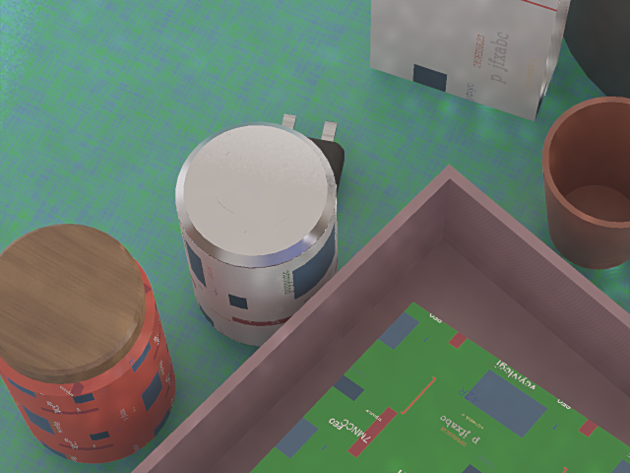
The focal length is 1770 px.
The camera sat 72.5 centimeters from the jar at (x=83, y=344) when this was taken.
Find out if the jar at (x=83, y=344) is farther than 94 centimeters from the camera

no

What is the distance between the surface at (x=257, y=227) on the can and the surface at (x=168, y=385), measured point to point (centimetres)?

9.8

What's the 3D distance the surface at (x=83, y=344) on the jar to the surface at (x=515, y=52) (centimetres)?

26.1

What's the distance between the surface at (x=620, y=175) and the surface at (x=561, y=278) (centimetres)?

9.7

